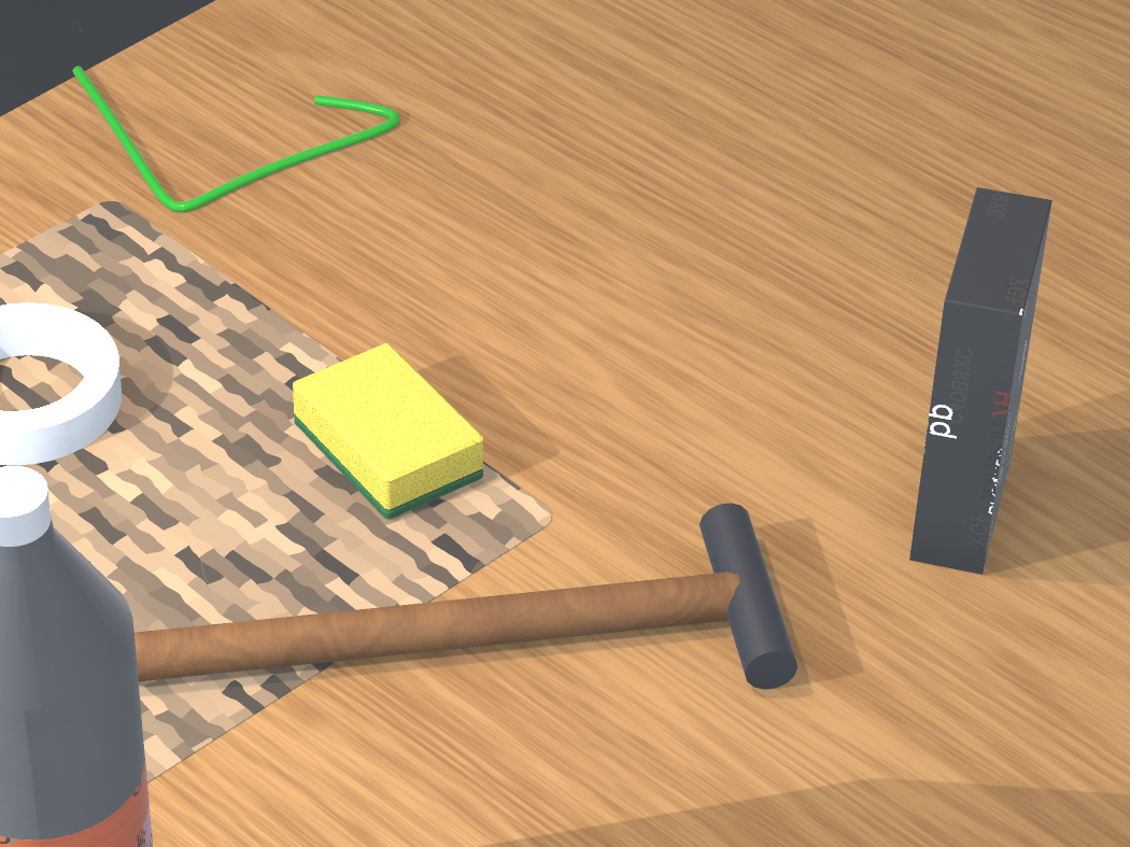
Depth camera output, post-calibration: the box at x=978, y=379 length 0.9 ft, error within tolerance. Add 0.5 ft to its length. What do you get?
1.4 ft
